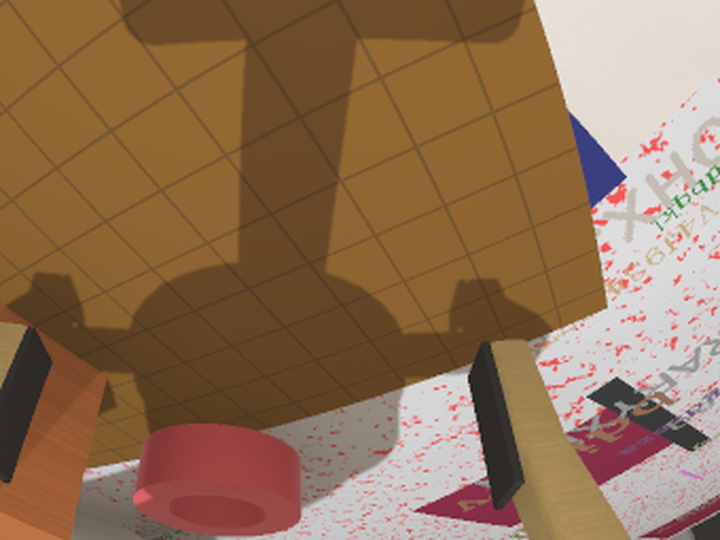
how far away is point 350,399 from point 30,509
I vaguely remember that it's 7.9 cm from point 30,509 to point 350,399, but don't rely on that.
Going straight from point 30,509 to point 350,399 covers 8.7 cm.
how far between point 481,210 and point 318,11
In the real scene, point 481,210 and point 318,11 are separated by 4.9 cm, point to point.
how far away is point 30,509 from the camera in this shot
Point 30,509 sits 9.1 cm from the camera.
